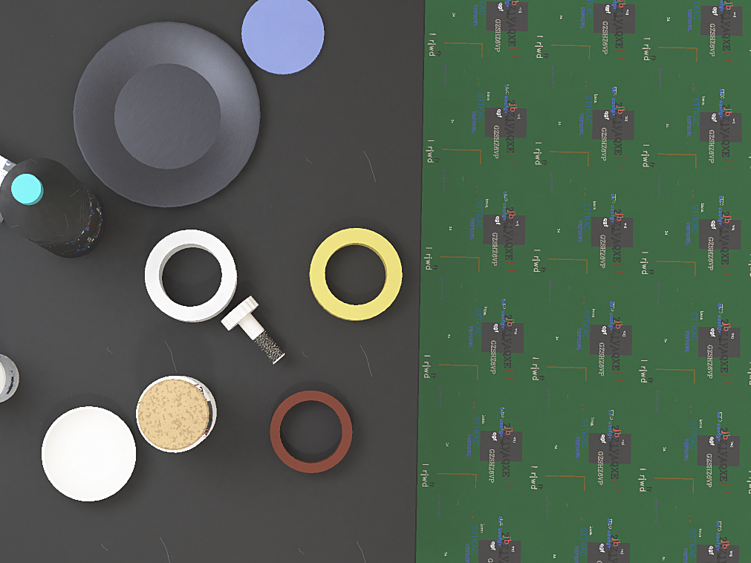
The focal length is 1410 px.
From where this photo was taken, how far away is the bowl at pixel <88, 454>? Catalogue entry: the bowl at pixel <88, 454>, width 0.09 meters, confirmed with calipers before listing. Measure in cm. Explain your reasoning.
Real span = 9.0 cm (given)
Endpoints: (55, 420), (122, 487)
Span in the image = √((122 - 55)² + (487 - 420)²) = 95 px
Distance from the camera = focal length × real span / span in the image = 1410 × 9.0 / 95 = 133.6 cm
